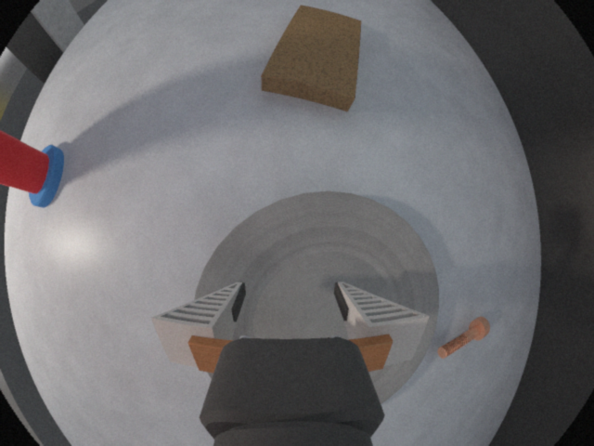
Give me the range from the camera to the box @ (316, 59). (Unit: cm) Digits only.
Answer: 18
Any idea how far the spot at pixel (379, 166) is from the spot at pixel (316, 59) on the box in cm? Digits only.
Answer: 13.6
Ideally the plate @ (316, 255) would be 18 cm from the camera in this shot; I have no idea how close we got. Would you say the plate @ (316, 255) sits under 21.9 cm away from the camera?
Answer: yes
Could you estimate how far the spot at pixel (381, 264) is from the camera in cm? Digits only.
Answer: 18.1
